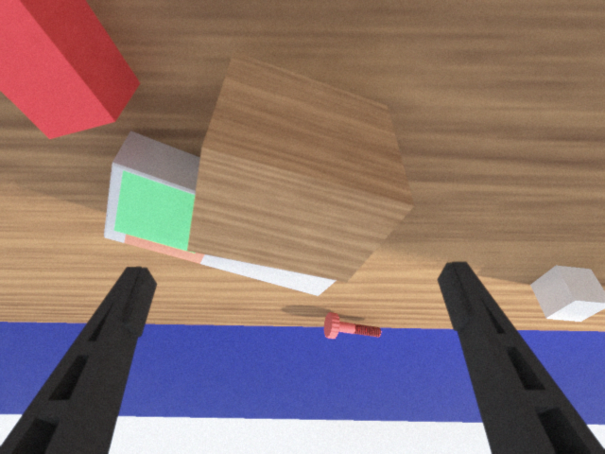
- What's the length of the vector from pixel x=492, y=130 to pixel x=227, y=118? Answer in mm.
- 108 mm.
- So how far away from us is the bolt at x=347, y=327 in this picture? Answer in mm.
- 261 mm.
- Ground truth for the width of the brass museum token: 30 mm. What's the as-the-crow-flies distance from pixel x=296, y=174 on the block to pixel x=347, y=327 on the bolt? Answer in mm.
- 200 mm.
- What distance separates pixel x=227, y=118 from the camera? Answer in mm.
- 91 mm.
